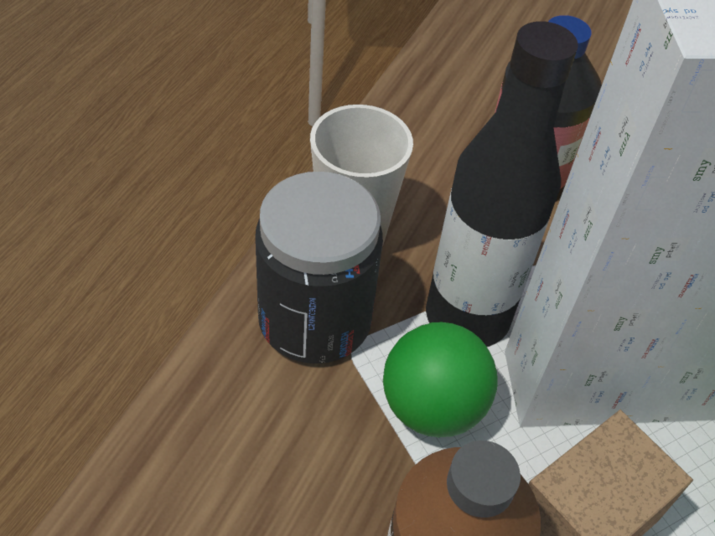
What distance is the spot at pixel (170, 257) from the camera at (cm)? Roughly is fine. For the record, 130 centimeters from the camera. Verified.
That's given as 130 centimeters.
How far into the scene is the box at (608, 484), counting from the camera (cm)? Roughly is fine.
Depth: 34 centimeters.
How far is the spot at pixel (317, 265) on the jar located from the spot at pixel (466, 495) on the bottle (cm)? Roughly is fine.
Straight line: 12 centimeters.
